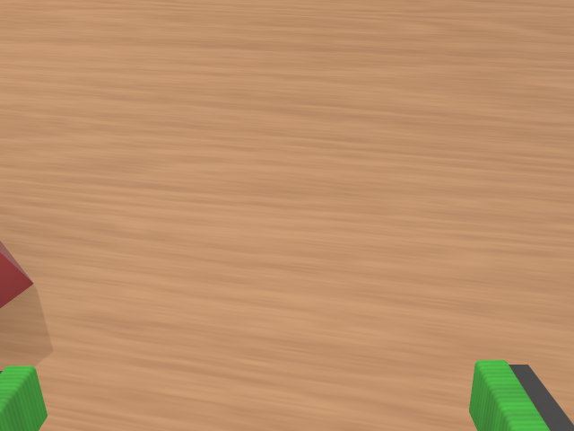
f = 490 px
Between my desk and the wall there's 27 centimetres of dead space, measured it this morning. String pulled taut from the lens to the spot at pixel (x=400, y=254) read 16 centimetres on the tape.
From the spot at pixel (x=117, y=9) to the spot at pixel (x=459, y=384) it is 23 centimetres.
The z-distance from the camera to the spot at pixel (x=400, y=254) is 16 centimetres.
